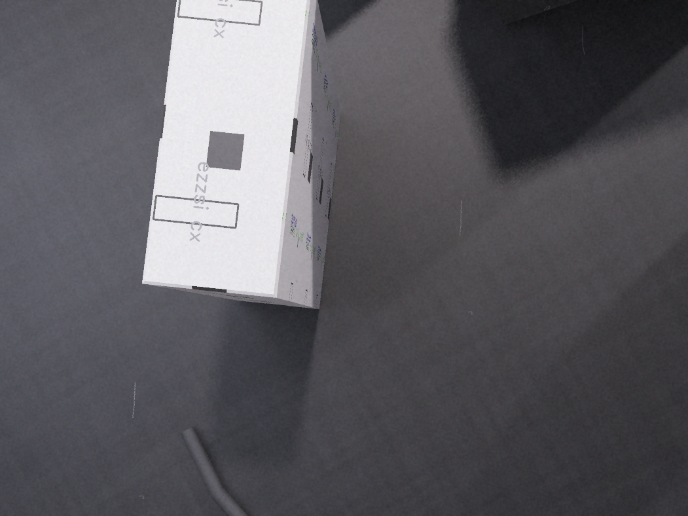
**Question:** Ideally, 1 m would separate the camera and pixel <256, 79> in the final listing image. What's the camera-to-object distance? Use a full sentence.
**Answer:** Seen from the camera, pixel <256, 79> lies at a depth of 0.262 m.

